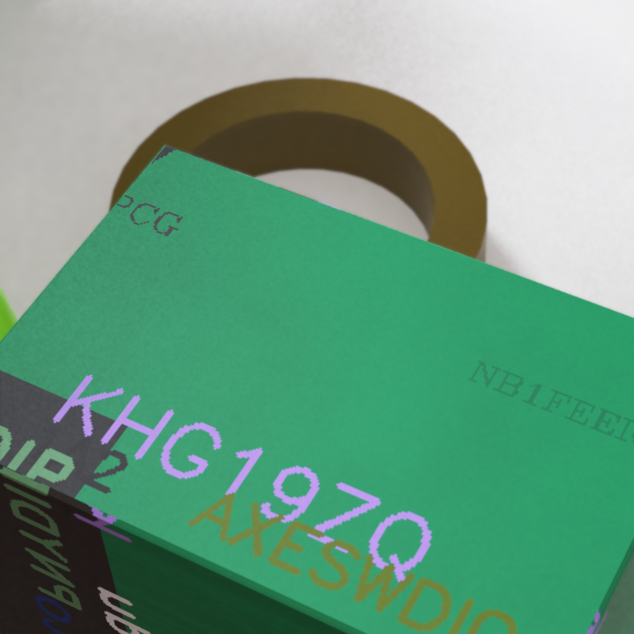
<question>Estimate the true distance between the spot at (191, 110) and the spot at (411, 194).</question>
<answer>Looks like 6.9 cm.</answer>
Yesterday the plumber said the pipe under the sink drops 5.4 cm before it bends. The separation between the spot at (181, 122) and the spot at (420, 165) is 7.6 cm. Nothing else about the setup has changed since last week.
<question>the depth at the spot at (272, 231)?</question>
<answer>The depth is 28.7 cm.</answer>
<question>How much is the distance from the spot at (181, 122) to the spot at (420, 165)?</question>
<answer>From what you told me, 7.6 cm.</answer>
